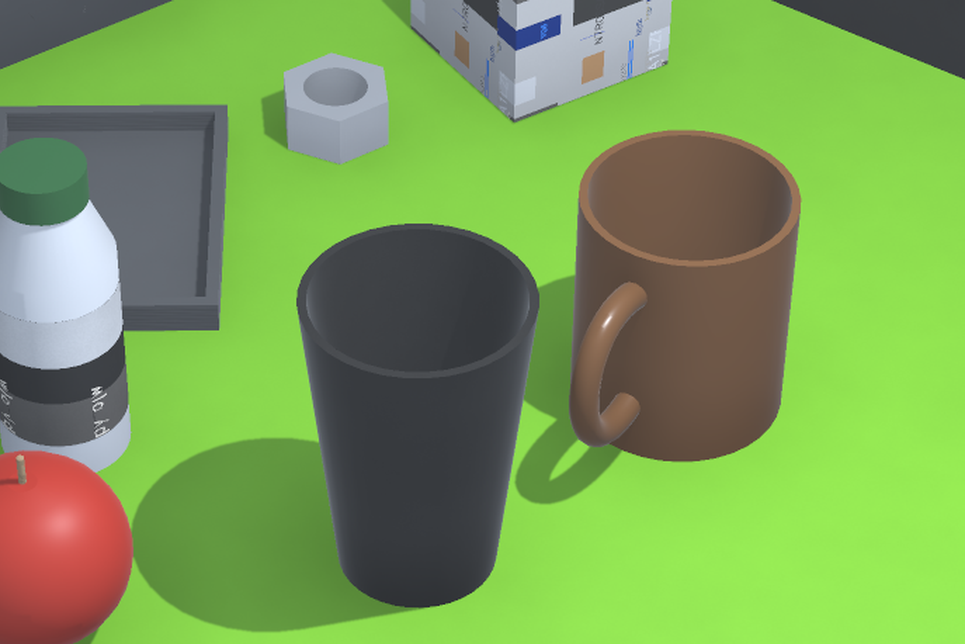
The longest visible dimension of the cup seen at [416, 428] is 12 cm.
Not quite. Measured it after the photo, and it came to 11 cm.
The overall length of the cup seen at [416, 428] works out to 11 cm.
